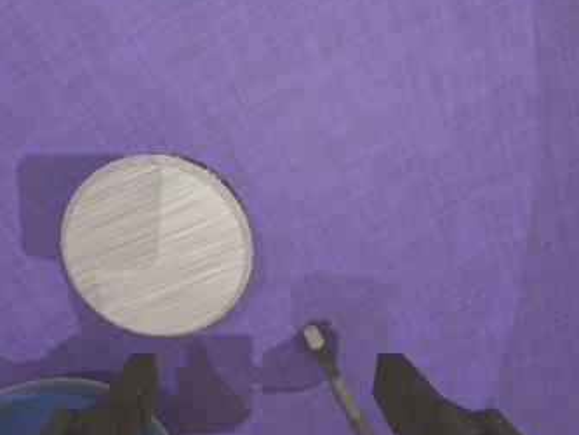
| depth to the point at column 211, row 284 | 5.3 inches. |
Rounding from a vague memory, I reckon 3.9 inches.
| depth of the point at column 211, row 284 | 5.3 inches. |
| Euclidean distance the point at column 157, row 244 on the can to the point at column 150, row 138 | 2.2 inches. |
